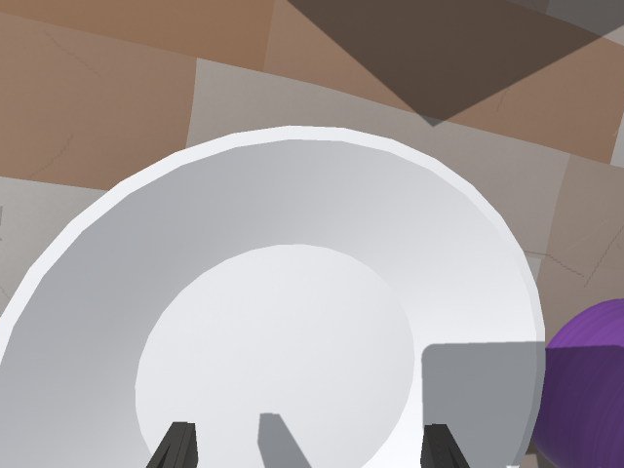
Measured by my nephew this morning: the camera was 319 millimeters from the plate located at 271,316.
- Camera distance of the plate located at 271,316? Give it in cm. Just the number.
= 31.9
